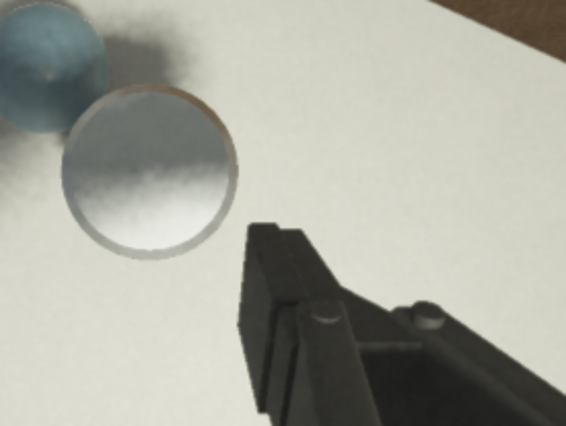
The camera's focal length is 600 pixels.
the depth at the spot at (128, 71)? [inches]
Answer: 13 inches
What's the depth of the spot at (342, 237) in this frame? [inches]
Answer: 13.9 inches
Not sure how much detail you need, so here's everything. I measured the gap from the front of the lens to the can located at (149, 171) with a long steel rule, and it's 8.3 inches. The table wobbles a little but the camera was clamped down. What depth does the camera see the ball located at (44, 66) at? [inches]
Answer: 10.1 inches
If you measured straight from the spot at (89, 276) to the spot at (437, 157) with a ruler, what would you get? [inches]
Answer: 8.1 inches
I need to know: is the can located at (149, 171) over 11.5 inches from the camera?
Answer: no
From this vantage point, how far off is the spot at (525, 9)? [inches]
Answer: 37.8 inches
